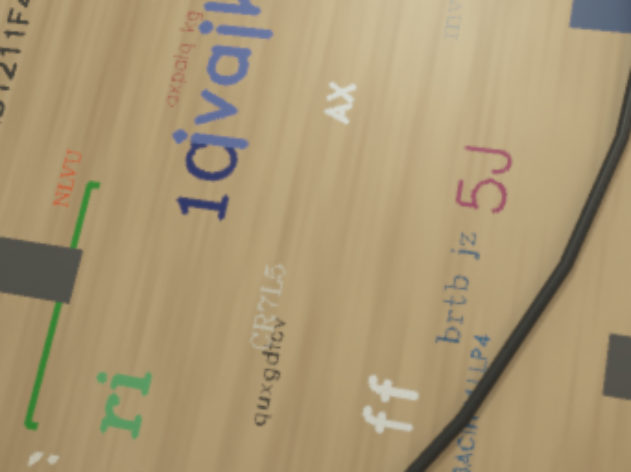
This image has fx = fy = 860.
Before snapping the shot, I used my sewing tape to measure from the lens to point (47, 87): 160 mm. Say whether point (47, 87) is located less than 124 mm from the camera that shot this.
no
